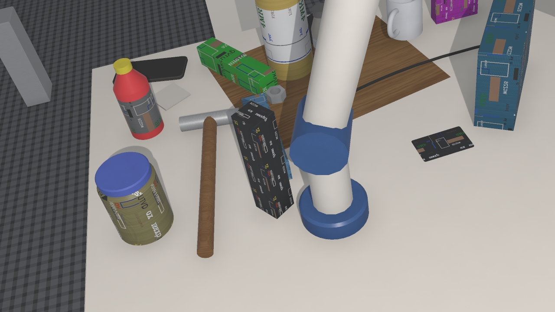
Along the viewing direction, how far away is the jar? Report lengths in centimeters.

approximately 93.4 centimetres

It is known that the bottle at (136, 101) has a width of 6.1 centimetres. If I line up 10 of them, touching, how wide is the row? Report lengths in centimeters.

61 centimetres

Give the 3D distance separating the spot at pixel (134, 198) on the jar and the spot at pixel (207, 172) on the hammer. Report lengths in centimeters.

approximately 16.3 centimetres

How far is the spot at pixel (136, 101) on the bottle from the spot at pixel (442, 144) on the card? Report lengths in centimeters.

approximately 52.4 centimetres

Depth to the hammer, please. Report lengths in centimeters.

approximately 106.6 centimetres

